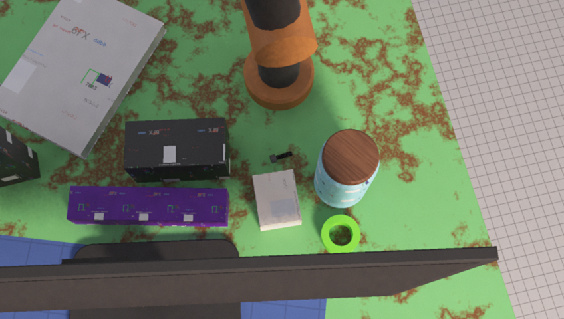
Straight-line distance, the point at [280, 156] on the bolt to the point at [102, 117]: 25 centimetres.
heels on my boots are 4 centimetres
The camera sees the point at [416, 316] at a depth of 78 centimetres.
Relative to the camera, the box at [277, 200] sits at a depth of 79 centimetres.
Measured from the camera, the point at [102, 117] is 83 centimetres away.
